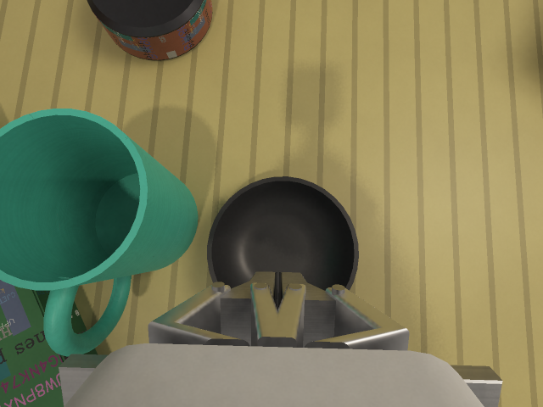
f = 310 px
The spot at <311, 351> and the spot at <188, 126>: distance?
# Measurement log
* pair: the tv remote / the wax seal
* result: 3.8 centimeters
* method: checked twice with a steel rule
20.2 centimeters.
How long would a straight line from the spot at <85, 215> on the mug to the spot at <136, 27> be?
13.1 centimeters.
